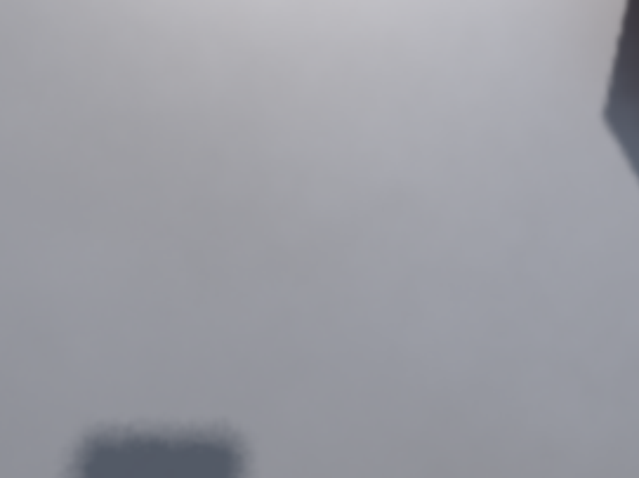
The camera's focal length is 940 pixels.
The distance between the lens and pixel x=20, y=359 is 19.9 centimeters.
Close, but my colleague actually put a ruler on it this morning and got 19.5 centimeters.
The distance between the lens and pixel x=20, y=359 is 19.5 centimeters.
